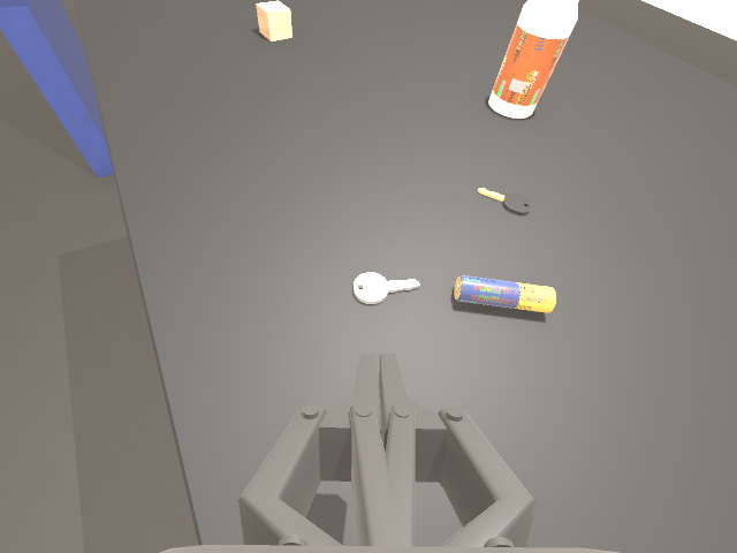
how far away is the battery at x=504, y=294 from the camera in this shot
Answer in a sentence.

The battery at x=504, y=294 sits 23.9 cm from the camera.

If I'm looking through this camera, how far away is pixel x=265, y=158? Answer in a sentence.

Pixel x=265, y=158 is at a depth of 32.6 cm.

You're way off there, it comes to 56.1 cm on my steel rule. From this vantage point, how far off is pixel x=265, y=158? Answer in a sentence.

Relative to the camera, pixel x=265, y=158 sits at a depth of 56.1 cm.

